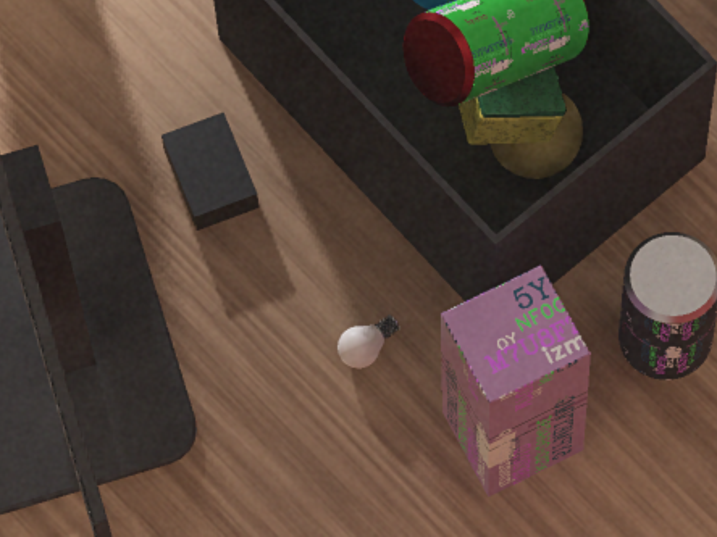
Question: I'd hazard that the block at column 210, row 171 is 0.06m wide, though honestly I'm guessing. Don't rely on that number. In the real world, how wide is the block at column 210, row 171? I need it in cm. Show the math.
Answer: Depth ≈ 289.7 cm
Endpoints: (177, 184), (242, 158)
Size in the image = √((242 − 177)² + (184 − 158)²) = 70 px
Focal length ≈ 4120 px
Real size = depth × size in the image / focal length = 289.7 × 70 / 4120 = 4.9 cm
